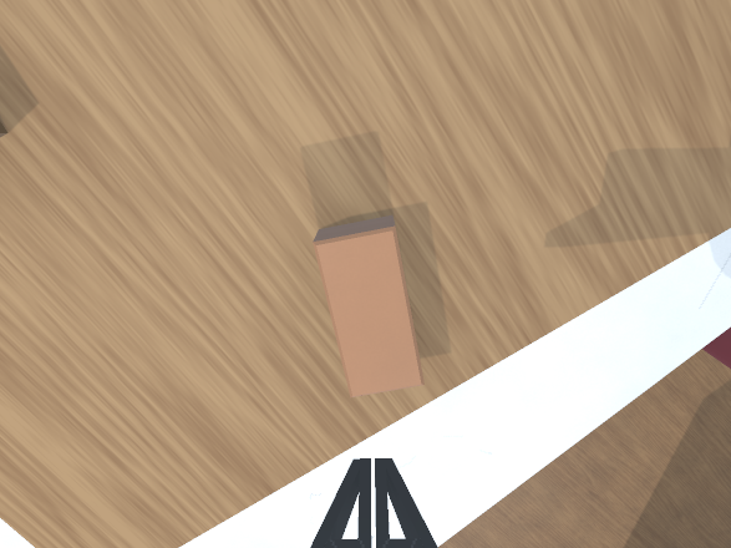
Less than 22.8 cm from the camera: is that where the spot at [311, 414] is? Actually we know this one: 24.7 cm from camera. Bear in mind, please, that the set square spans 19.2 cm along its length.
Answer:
No
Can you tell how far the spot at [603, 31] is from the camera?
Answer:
About 19.2 cm
